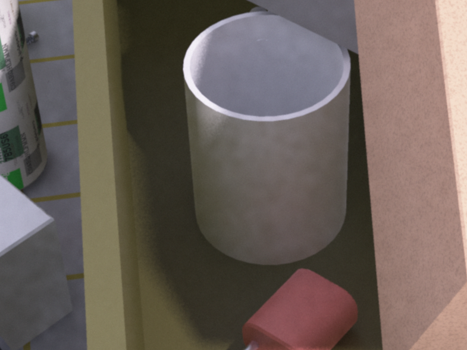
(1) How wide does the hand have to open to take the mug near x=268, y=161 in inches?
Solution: approximately 3 inches
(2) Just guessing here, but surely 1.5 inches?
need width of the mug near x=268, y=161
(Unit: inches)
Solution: approximately 3 inches
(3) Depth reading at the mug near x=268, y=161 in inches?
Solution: approximately 24.7 inches
